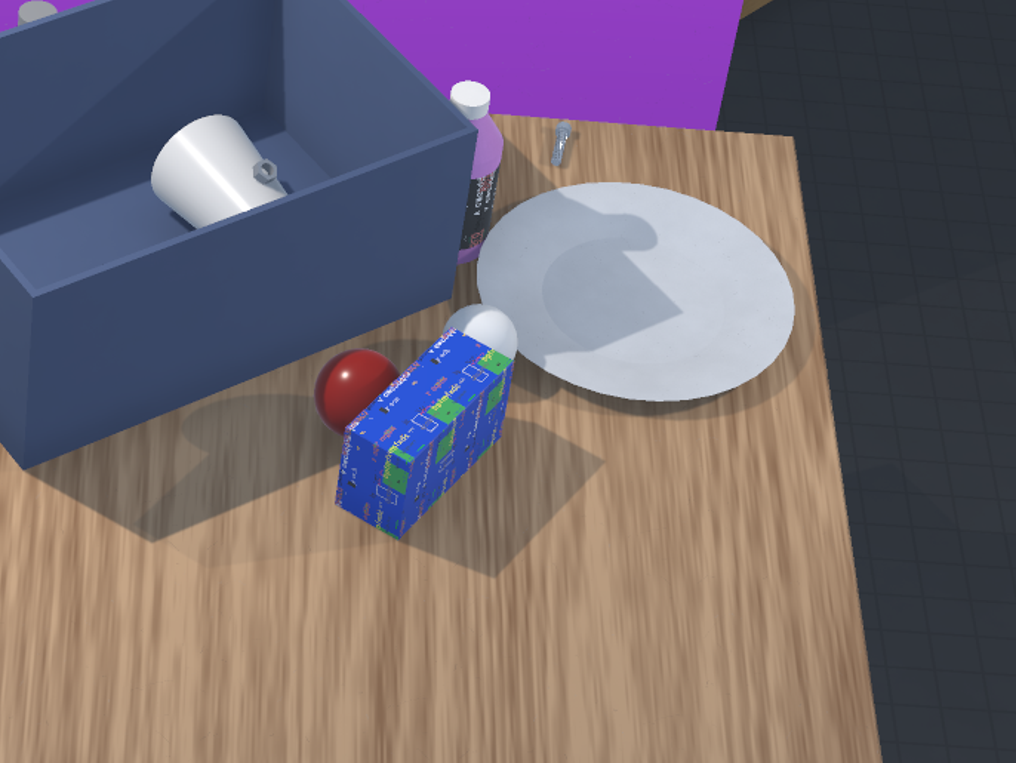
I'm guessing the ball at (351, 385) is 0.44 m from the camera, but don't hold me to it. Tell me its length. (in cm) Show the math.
Depth ≈ 262.8 cm
Edges: (319, 415), (378, 352)
Span in pixels = √((378 − 319)² + (415 − 352)²) = 86 px
Focal length ≈ 3640 px
True span = depth × span in pixels ÷ focal length = 262.8 × 86 ÷ 3640 = 6.2 cm
